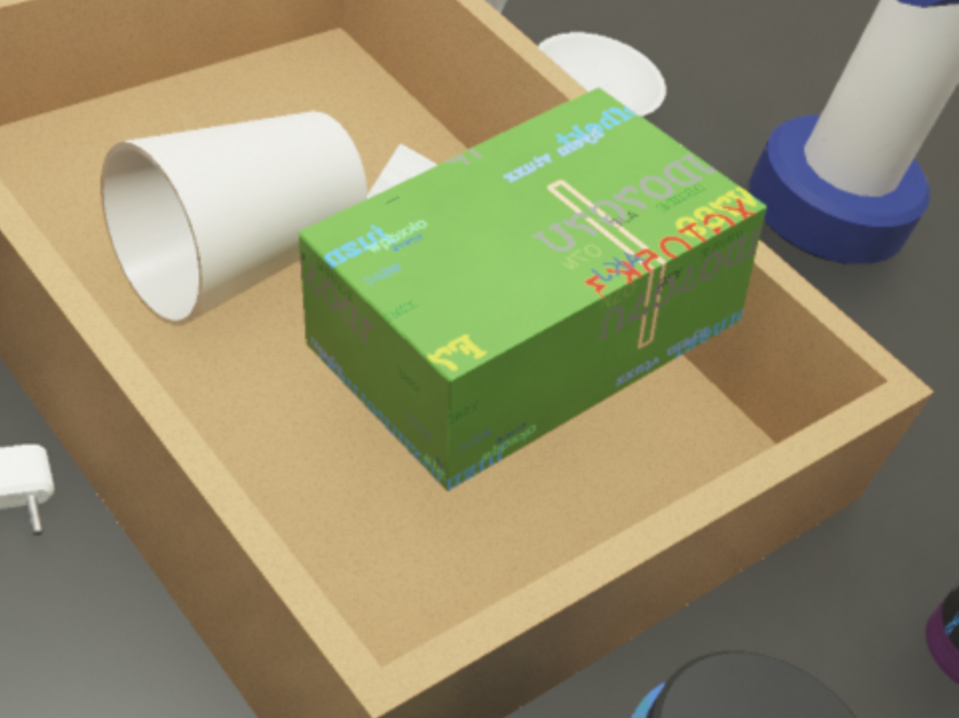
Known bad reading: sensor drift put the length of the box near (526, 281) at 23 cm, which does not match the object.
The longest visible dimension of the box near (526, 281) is 17.4 cm.
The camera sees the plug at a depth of 59.8 cm.
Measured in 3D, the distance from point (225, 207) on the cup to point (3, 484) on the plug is 14.7 cm.
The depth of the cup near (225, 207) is 63.8 cm.
